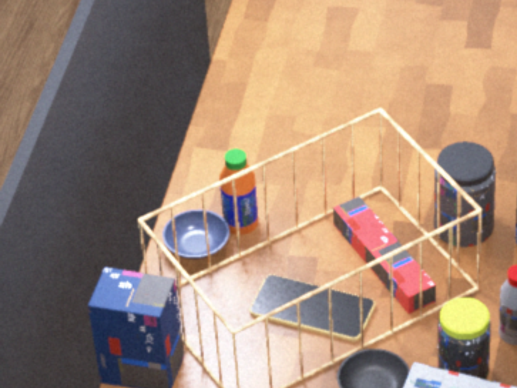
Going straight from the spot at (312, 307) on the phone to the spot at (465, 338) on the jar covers 0.26 meters.
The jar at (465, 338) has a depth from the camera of 2.64 meters.
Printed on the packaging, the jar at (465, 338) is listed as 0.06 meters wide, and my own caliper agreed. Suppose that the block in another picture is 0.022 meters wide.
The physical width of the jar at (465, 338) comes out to 0.06 meters.
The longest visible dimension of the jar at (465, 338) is 0.09 meters.
